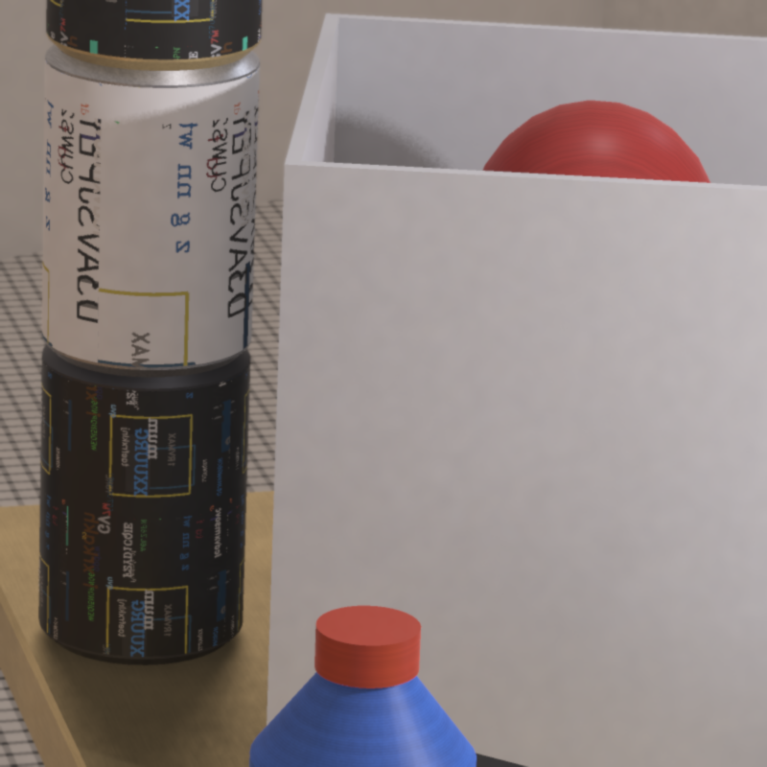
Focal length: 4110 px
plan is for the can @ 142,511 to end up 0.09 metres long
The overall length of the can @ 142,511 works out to 0.11 metres.
